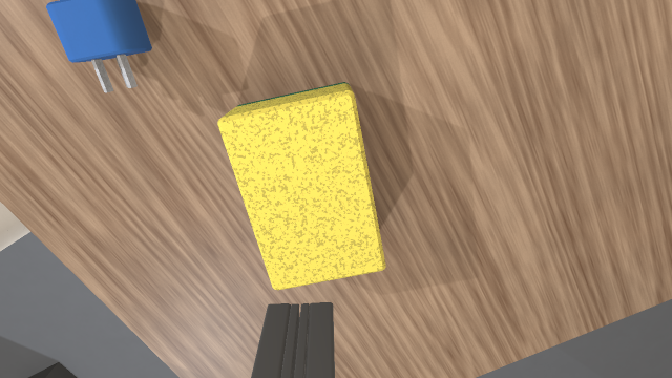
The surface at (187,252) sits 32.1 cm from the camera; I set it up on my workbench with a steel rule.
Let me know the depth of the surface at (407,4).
Depth: 25.1 cm.

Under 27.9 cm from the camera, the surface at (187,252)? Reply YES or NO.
NO.

